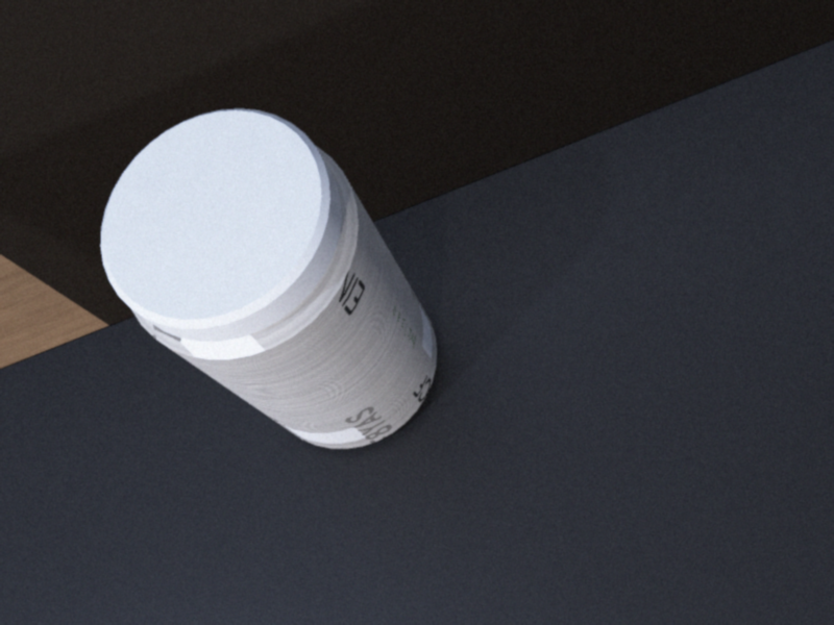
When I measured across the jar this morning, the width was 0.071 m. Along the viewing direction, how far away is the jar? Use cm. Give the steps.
Actual span = 7.1 cm (given)
Edges: (195, 364), (359, 200)
Span in pixels = sqrt((359 - 195)^2 + (364 - 200)^2) = 232 px
Focal length ≈ 900 px
Depth = focal length * actual span / span in pixels = 900 * 7.1 / 232 = 27.5 cm
